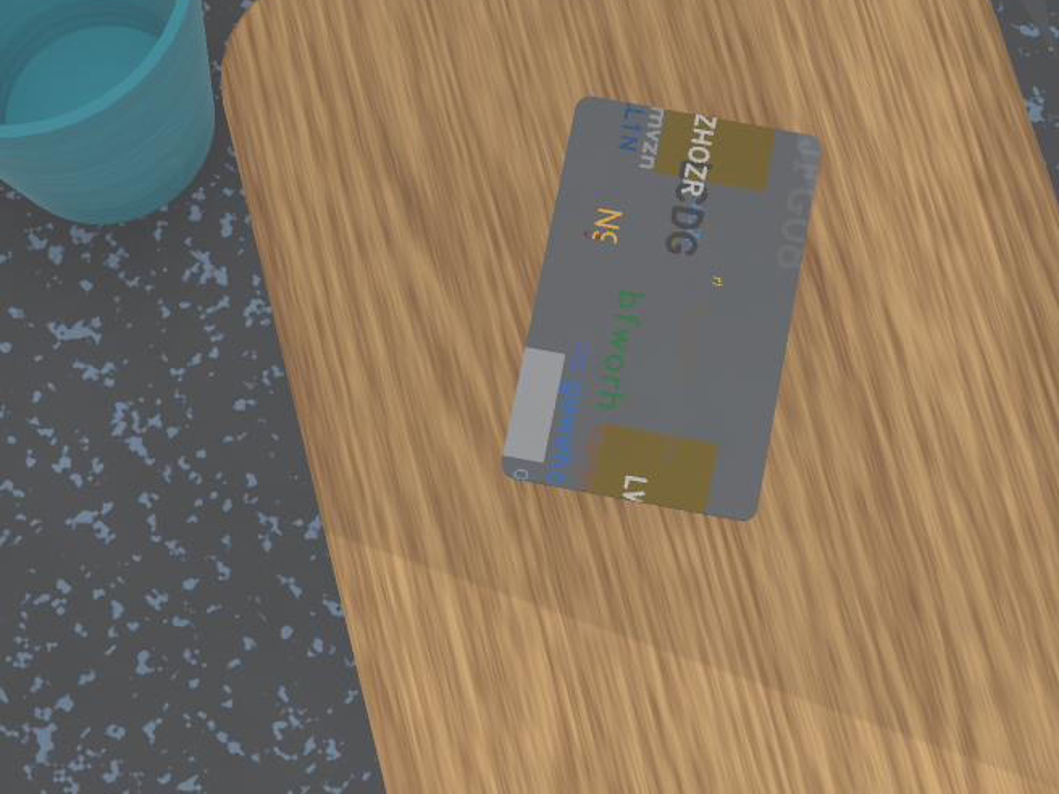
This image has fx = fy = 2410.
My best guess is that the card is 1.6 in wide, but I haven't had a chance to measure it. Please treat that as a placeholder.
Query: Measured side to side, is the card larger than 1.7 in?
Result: Yes
